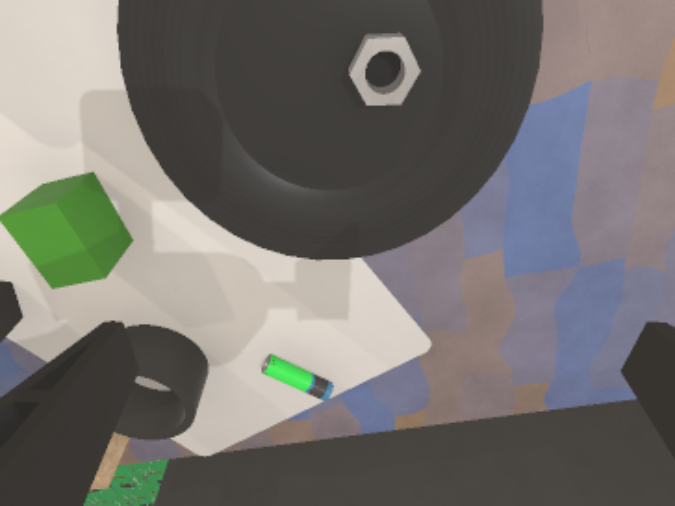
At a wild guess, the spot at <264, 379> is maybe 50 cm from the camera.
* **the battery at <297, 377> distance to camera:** 36 cm.
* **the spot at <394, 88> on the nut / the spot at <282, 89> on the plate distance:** 6 cm.
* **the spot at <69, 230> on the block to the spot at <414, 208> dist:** 21 cm.
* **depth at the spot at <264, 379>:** 39 cm.
